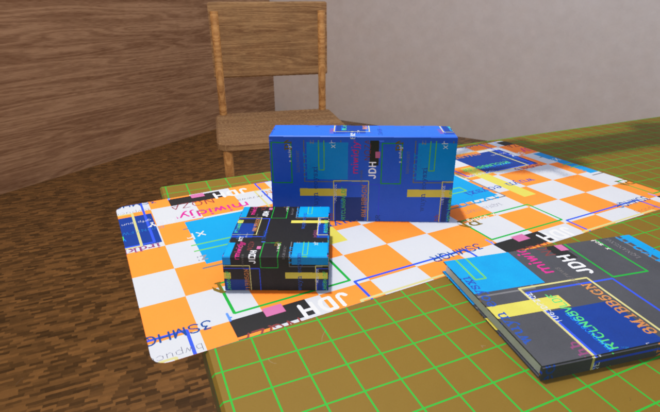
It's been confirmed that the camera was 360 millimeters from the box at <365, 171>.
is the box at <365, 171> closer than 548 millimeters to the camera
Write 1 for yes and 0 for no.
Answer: 1
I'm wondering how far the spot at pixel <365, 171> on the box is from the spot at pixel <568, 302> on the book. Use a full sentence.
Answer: In the real scene, the spot at pixel <568, 302> on the book and the spot at pixel <365, 171> on the box are separated by 164 millimeters, point to point.
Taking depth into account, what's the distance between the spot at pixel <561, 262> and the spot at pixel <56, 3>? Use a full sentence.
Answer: The Euclidean distance from the spot at pixel <561, 262> to the spot at pixel <56, 3> measures 2202 millimeters.
